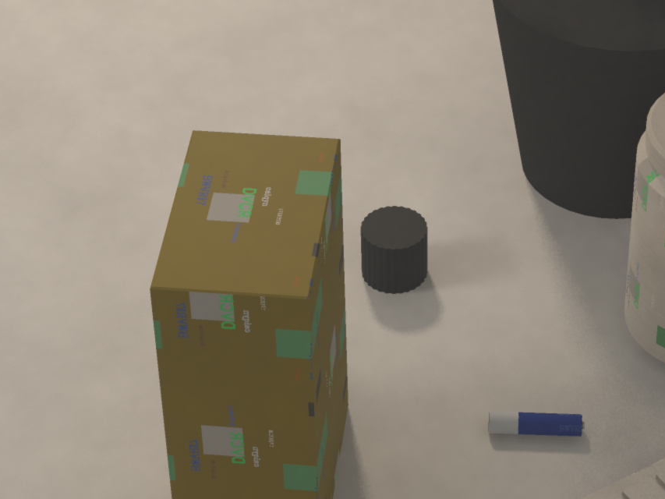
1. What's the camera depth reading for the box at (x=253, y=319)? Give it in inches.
about 37 inches
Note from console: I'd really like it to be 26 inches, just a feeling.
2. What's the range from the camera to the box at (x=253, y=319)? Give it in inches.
about 37 inches
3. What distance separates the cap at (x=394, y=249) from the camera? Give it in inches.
about 46 inches
